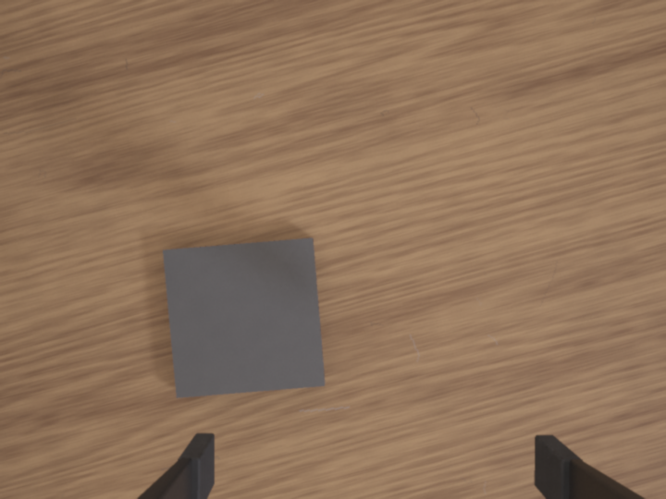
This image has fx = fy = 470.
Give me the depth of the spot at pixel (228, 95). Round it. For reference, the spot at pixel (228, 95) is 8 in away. 8 in.
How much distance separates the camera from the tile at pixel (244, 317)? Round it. 8 in.
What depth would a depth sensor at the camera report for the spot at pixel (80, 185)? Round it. 8 in.
